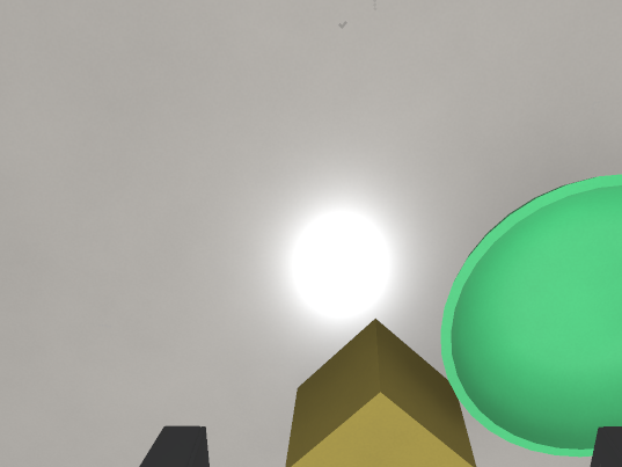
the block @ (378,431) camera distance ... 5.9 inches
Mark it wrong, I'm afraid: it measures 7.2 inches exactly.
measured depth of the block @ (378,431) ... 7.2 inches
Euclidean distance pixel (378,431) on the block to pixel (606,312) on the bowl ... 4 inches
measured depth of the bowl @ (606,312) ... 8.1 inches
